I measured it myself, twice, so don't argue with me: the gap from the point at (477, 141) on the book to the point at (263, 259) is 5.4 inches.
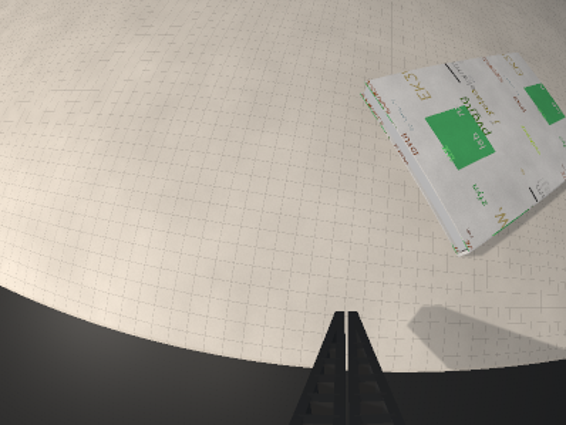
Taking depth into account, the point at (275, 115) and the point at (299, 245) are 2.9 inches apart.
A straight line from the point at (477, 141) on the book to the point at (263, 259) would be 5.4 inches long.
